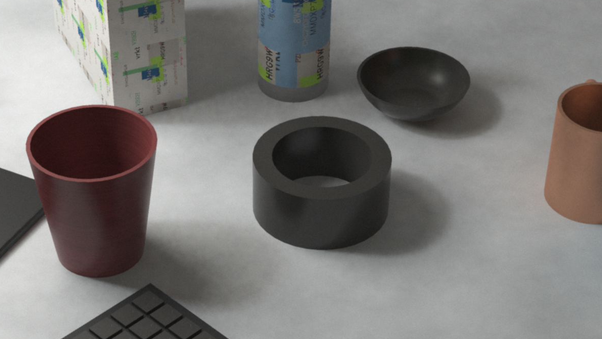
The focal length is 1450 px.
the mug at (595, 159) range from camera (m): 1.075
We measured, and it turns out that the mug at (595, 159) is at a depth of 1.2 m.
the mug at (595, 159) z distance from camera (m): 1.2
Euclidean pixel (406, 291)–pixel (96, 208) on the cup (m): 0.256
